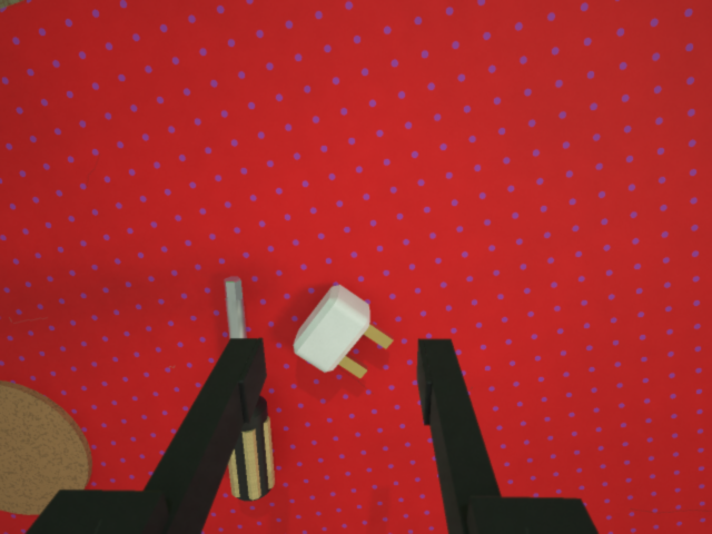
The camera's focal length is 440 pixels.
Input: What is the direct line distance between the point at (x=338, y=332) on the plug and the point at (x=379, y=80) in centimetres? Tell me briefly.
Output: Looks like 11.6 centimetres.
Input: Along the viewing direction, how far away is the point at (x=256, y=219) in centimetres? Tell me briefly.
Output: 22.1 centimetres from the camera.
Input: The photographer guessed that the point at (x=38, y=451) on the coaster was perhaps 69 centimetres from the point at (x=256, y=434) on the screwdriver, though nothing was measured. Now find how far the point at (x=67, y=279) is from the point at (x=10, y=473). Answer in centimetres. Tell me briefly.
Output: roughly 14.4 centimetres
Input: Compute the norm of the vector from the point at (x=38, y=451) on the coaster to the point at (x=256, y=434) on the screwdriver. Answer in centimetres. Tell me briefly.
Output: Close to 14.7 centimetres.
